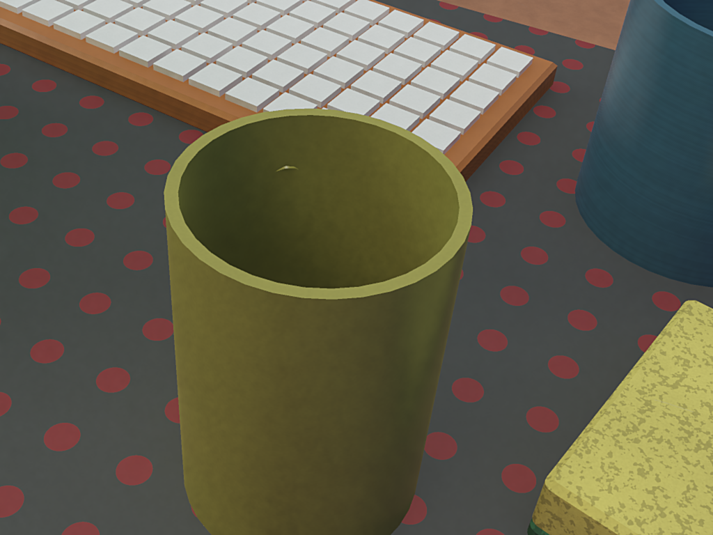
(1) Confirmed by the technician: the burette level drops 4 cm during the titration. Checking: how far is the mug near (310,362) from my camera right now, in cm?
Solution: about 20 cm
